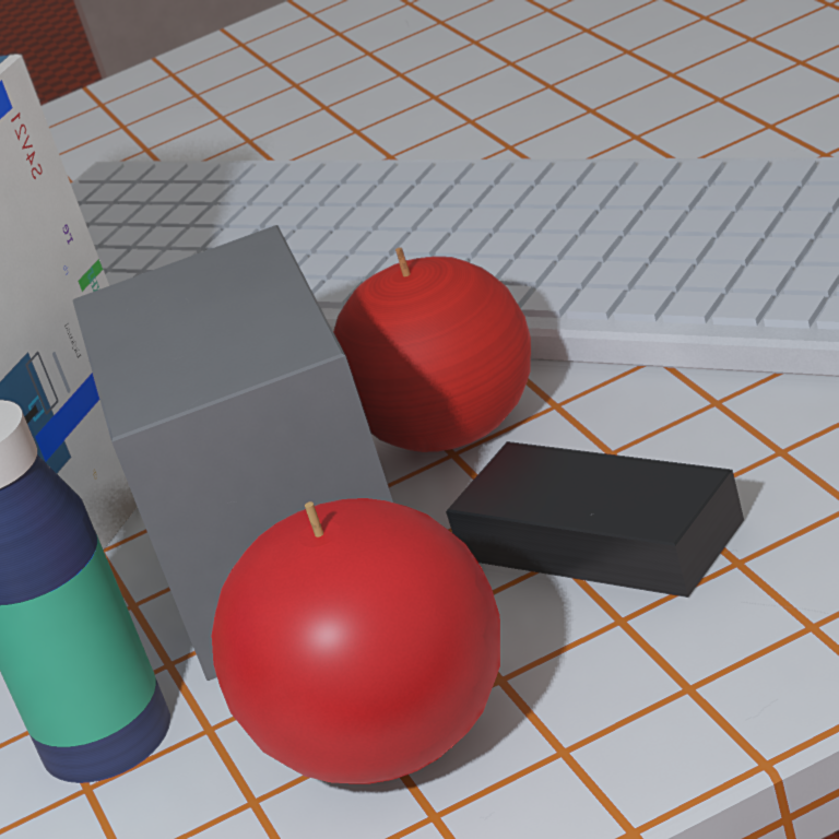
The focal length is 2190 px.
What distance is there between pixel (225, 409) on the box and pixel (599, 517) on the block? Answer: 12.1 centimetres
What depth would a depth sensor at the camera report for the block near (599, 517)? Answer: 67.3 centimetres
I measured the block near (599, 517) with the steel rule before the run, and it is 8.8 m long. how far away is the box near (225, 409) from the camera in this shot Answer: 65.3 centimetres
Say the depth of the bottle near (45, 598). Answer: 63.6 centimetres
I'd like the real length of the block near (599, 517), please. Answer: That 8.8 m doesn't fit this picture. I'd estimate 8.8 centimetres.
